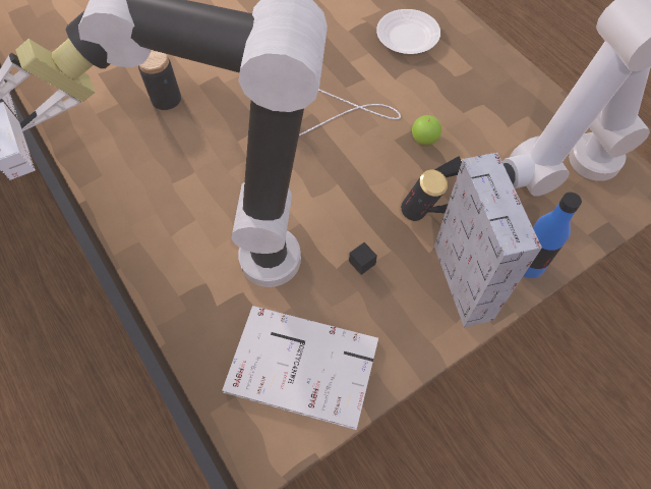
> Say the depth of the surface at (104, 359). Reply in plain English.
The distance between the lens and the surface at (104, 359) is 192.7 cm.
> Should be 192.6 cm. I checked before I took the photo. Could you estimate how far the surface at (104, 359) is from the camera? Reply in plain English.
In camera coordinates, the surface at (104, 359) has a depth of 192.6 cm.
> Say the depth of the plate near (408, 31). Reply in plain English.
The distance from the camera to the plate near (408, 31) is 145.5 cm.
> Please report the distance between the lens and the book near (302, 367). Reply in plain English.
The range from the camera to the book near (302, 367) is 103.5 cm.
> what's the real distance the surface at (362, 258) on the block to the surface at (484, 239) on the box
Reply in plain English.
Going straight from the surface at (362, 258) on the block to the surface at (484, 239) on the box covers 28 cm.
